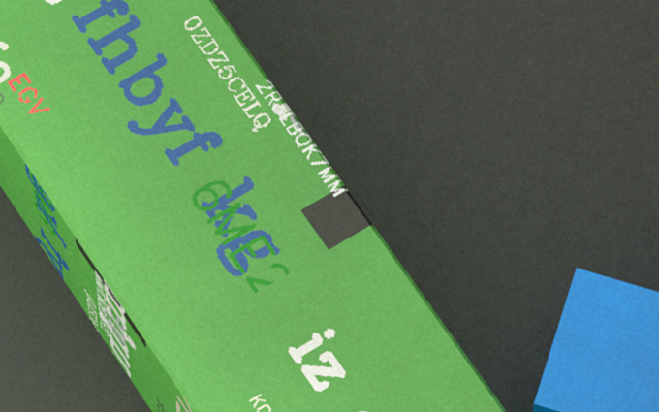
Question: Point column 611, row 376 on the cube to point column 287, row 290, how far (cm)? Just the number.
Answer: 6.3

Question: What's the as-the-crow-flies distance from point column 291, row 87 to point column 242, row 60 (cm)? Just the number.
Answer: 4.1

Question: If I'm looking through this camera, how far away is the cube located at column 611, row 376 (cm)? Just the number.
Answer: 70.5

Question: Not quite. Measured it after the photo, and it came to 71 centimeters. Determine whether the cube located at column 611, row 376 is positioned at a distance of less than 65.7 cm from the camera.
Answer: no

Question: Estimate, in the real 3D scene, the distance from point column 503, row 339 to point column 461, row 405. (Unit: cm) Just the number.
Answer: 4.8

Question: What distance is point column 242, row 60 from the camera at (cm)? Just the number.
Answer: 72.6

